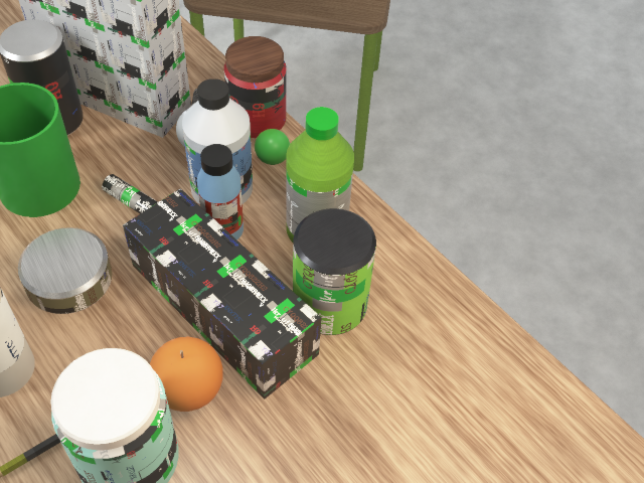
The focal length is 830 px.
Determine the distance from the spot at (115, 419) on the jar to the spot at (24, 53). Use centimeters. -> 42.9 centimeters
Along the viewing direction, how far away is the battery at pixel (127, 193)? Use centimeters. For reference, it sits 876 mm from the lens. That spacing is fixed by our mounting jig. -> 87.6 centimeters
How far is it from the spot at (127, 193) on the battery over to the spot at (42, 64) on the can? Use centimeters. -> 15.7 centimeters
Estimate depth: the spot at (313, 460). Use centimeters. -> 72.8 centimeters
